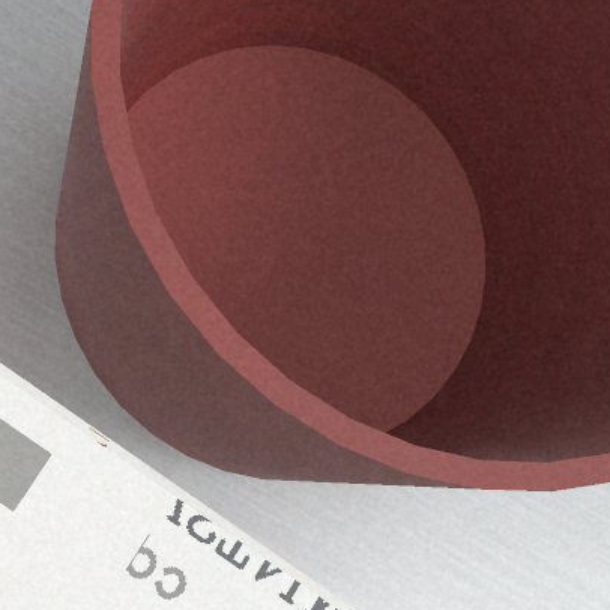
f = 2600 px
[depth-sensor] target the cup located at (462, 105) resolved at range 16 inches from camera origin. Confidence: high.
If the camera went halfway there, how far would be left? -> 8 inches
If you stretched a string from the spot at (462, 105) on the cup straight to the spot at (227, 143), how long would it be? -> About 1.5 inches
